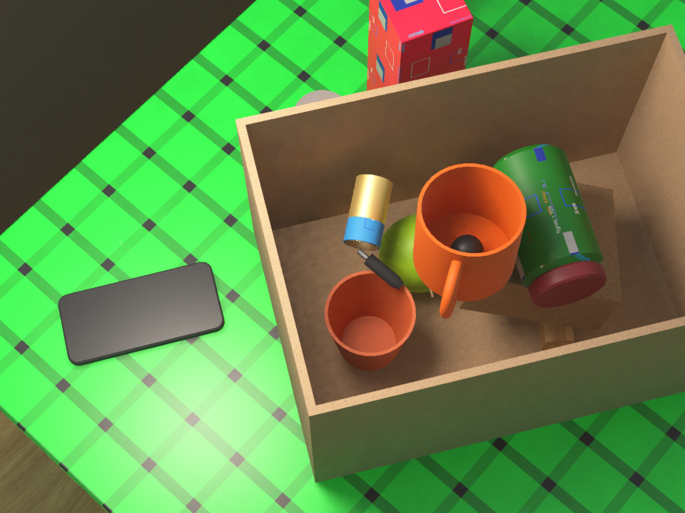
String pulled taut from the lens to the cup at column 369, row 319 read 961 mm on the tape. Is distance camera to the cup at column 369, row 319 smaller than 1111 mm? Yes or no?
Yes
